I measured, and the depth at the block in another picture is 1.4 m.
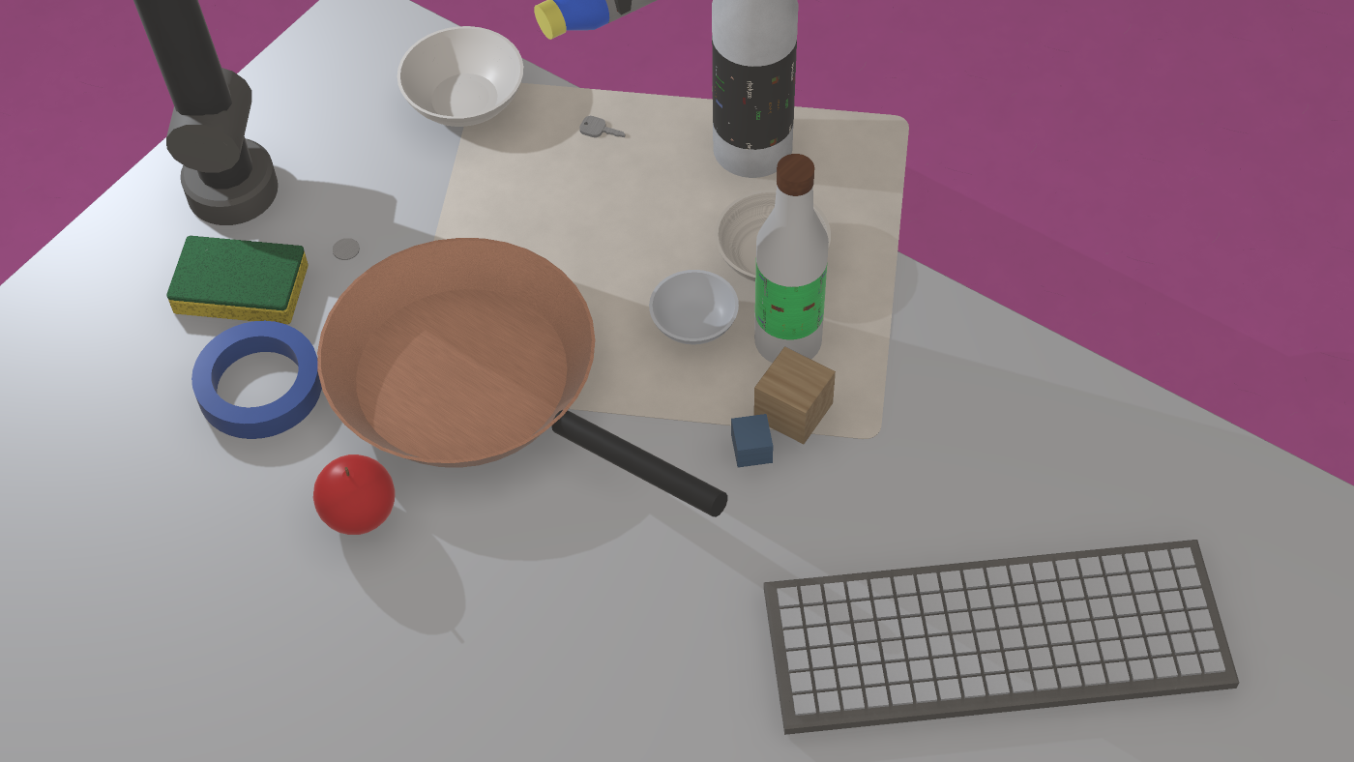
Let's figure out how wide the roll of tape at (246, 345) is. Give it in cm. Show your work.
Distance: about 169.7 cm
Edge pixels: (196, 400), (317, 360)
Apparent span = sqrt((317 - 196)^2 + (400 - 360)^2) = 127 px
Focal length: about 1950 px
Actual span = distance * apparent span / focal length = 169.7 * 127 / 1950 = 11.1 cm
